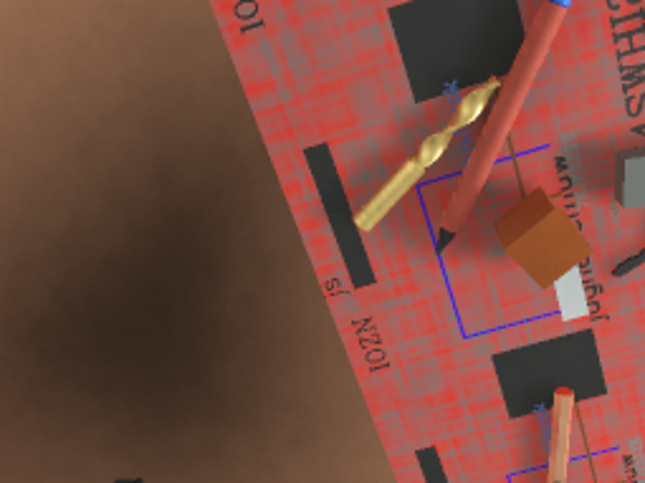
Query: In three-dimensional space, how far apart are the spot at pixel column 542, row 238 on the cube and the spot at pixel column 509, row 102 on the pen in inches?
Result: Estimated: 2.4 inches.
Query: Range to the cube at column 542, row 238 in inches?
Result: Its depth is about 12.6 inches.
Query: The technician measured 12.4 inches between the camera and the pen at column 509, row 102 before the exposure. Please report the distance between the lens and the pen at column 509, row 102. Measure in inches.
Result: I'll go with the given 12.4 inches.
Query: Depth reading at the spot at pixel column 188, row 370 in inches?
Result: Depth: 50.6 inches.
